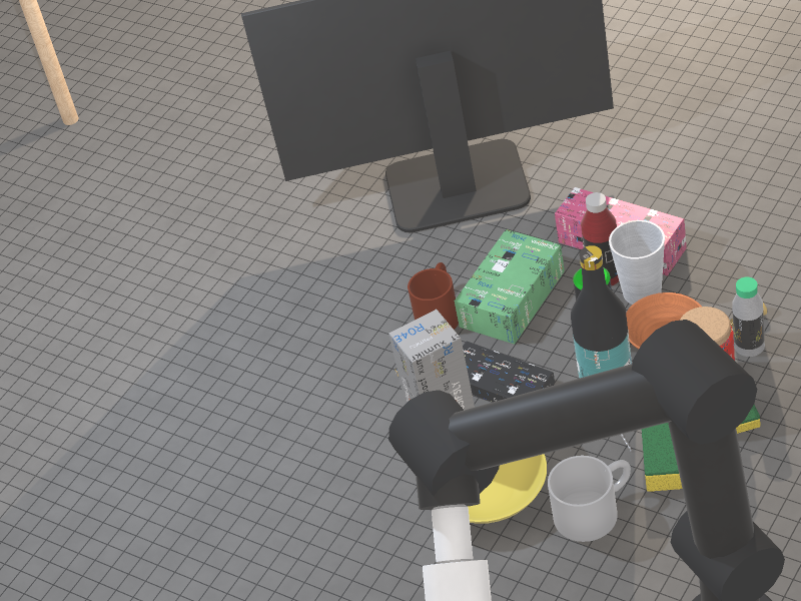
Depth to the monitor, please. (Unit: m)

3.05

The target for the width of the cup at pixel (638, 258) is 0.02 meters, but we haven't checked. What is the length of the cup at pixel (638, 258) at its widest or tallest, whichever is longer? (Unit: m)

0.11

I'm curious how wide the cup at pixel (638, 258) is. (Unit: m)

0.07

